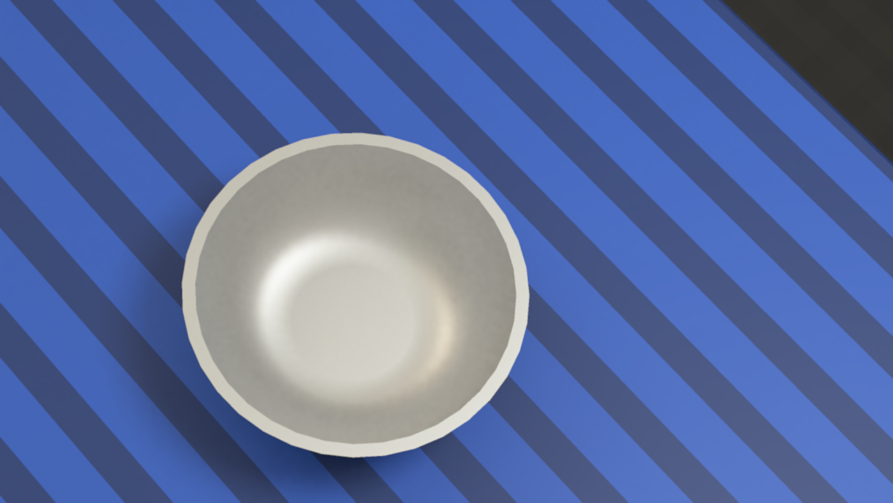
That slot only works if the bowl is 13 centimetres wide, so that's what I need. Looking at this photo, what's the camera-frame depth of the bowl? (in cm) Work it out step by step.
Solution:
Actual size ≈ 8.0 cm
Edges: (189, 247), (521, 342)
Apparent size = sqrt((521 - 189)^2 + (342 - 247)^2) = 345 px
Focal length ≈ 1750 px
Distance from the camera = focal length * actual size / apparent size = 1750 * 8.0 / 345 = 40.6 cm
